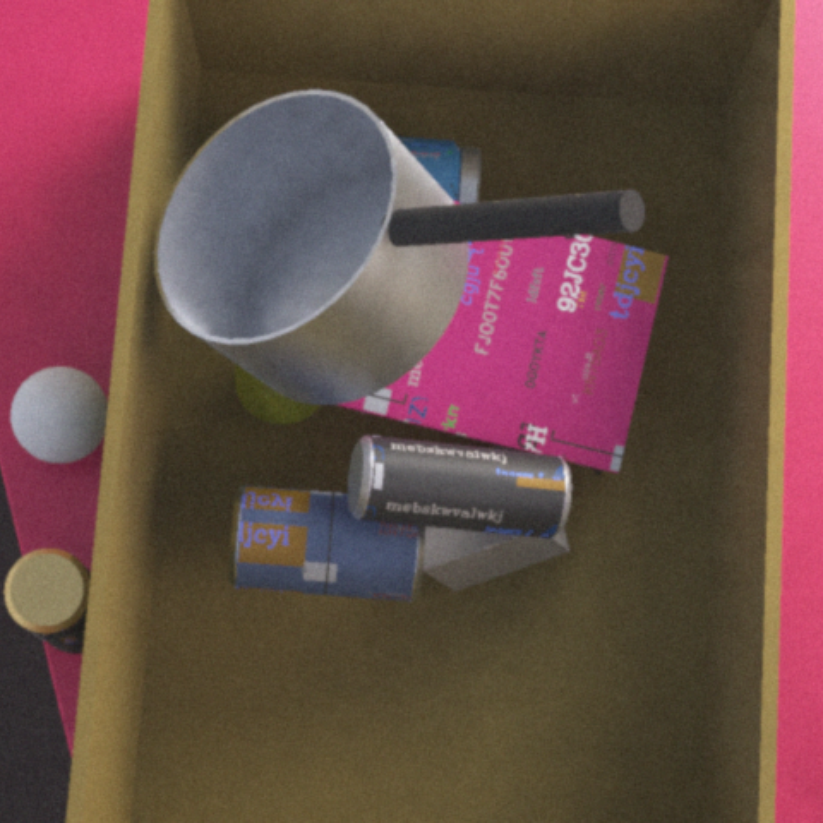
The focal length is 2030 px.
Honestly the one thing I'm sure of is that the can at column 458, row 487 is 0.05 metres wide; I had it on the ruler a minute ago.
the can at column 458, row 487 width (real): 0.05 metres
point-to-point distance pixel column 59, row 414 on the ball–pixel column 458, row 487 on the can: 0.27 metres
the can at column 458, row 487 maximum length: 0.13 metres
